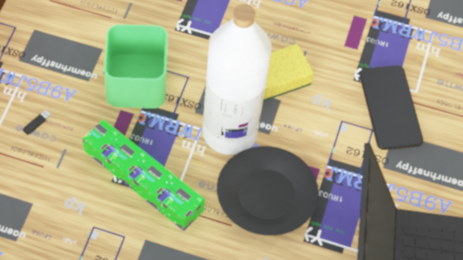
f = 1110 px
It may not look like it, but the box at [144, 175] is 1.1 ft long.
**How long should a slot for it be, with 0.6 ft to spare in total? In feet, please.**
Going by the figure you gave, it's 1.7 ft.

